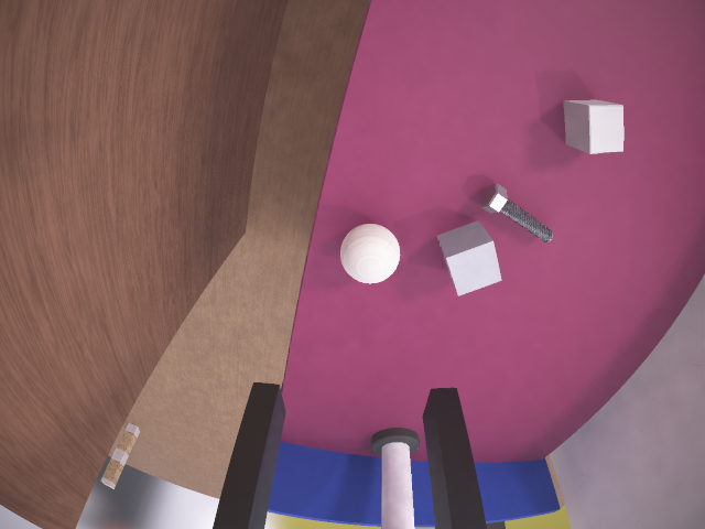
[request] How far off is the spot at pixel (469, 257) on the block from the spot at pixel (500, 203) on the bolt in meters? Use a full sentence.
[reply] Going straight from the spot at pixel (500, 203) on the bolt to the spot at pixel (469, 257) on the block covers 0.06 m.
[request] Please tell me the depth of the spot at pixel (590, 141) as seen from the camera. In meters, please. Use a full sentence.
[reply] The distance from the camera to the spot at pixel (590, 141) is 0.22 m.
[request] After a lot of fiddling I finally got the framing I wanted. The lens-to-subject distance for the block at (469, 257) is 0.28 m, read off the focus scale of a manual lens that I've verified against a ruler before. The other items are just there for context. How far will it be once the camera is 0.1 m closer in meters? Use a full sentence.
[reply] That comes to 0.18 m.
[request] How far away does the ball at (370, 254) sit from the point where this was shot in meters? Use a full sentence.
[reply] Relative to the camera, the ball at (370, 254) sits at a depth of 0.28 m.
